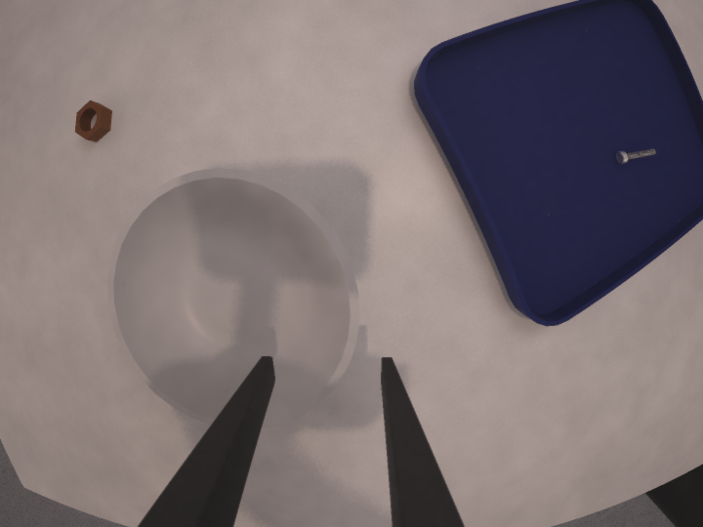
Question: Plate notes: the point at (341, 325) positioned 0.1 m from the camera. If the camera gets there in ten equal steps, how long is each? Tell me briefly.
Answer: Going by the figure you gave, it's 0.01 m.

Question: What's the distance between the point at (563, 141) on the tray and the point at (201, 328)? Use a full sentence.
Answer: In the real scene, the point at (563, 141) on the tray and the point at (201, 328) are separated by 0.14 m, point to point.

